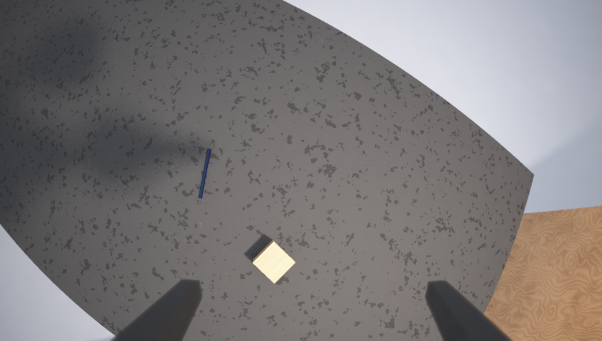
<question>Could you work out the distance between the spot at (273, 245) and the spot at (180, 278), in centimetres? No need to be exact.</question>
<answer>14 centimetres.</answer>
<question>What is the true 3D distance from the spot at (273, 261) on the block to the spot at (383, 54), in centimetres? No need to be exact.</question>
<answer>105 centimetres.</answer>
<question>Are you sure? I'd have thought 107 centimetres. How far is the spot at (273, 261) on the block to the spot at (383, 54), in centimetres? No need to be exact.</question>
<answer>105 centimetres.</answer>
